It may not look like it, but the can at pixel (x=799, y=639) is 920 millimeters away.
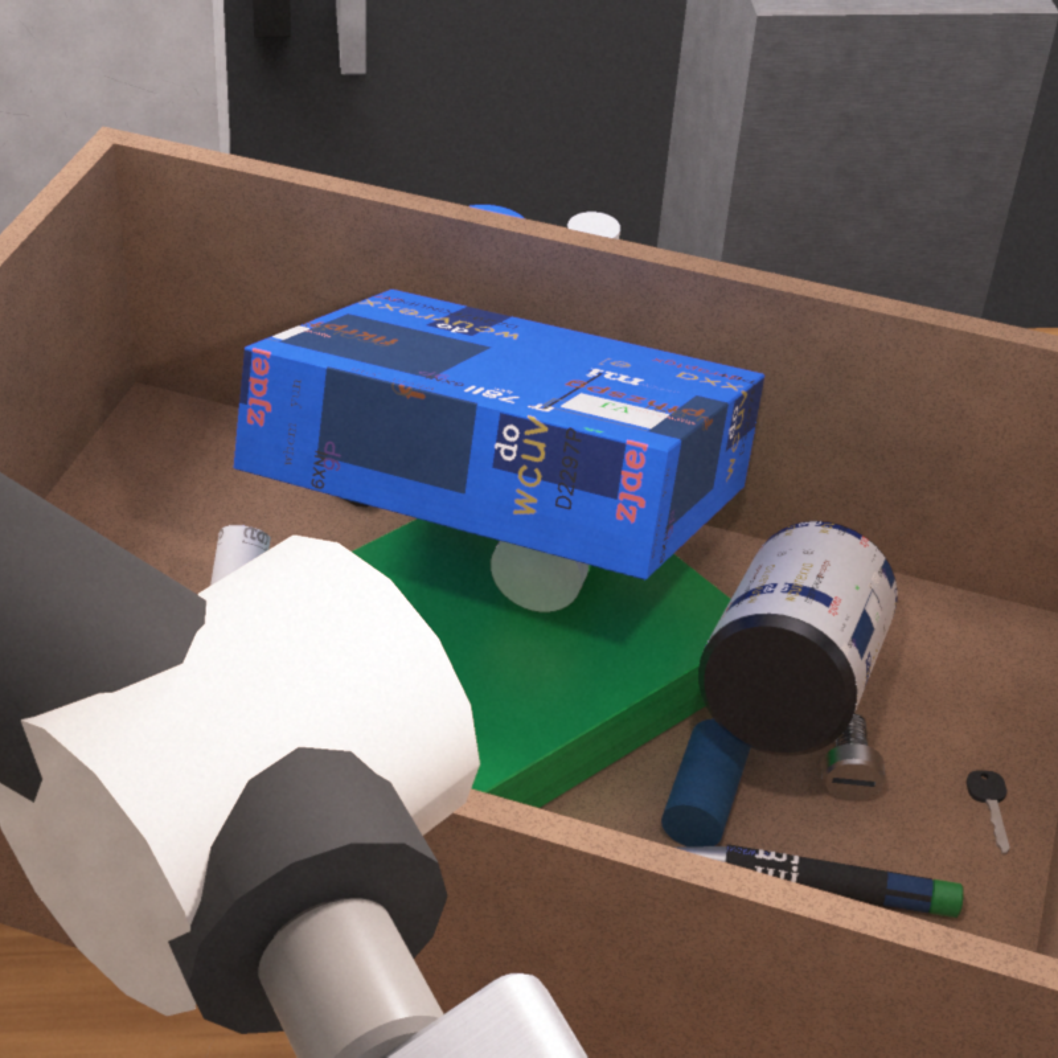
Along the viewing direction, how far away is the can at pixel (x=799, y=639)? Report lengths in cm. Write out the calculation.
Distance = 92.0 cm (given)
So the depth is 92.0 cm.
